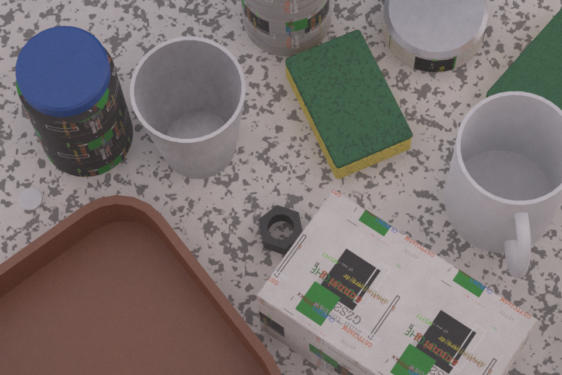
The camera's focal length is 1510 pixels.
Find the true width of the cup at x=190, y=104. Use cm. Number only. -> 8.4
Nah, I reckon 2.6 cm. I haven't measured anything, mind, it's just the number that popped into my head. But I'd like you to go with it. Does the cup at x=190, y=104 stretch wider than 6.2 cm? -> Yes.
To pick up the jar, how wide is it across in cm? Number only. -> 7.2
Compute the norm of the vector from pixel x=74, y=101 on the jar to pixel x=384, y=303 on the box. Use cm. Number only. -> 26.7
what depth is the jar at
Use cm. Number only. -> 109.1
